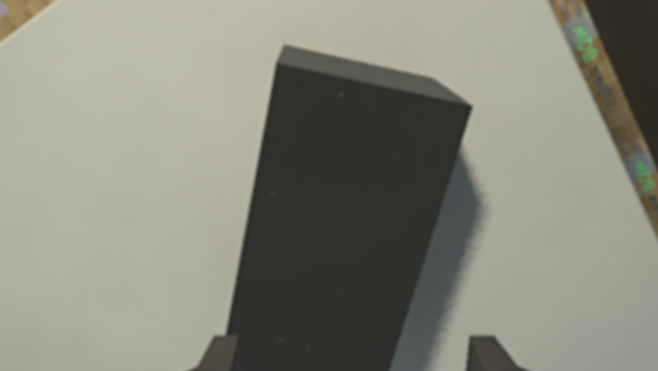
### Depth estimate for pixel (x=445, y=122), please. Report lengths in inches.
10.5

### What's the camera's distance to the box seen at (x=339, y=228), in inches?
11.1

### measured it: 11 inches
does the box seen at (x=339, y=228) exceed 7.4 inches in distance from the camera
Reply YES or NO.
YES

